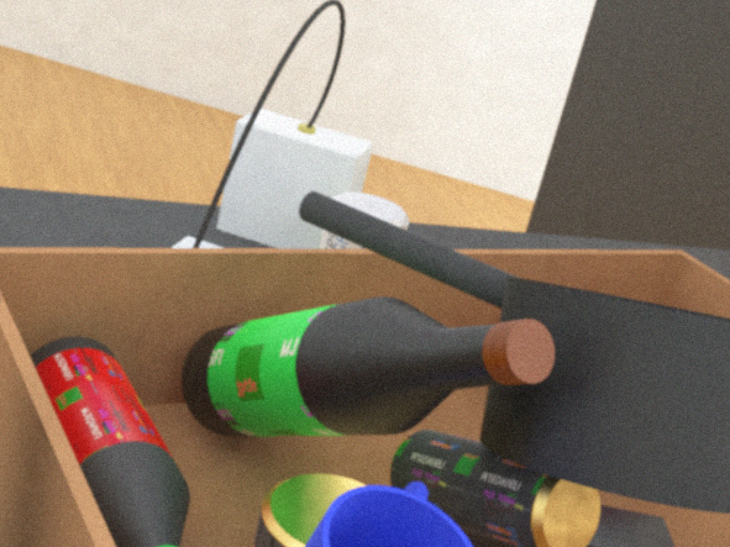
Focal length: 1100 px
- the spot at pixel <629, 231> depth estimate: 87 inches.
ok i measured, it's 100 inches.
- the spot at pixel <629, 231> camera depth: 100 inches.
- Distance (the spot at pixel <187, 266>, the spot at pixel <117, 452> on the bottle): 8 inches.
